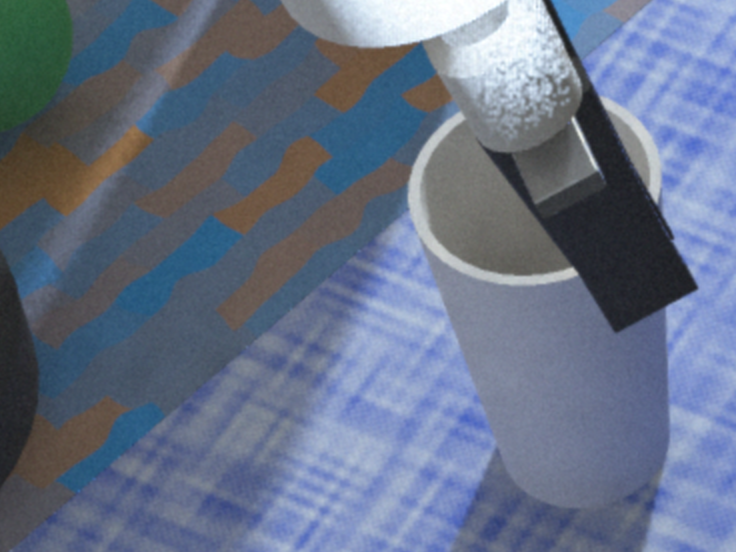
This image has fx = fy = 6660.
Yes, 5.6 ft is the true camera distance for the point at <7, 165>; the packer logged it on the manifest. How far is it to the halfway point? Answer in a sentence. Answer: That comes to 2.8 ft.
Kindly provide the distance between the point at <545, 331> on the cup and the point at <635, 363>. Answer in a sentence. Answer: The point at <545, 331> on the cup and the point at <635, 363> are 0.1 ft apart.
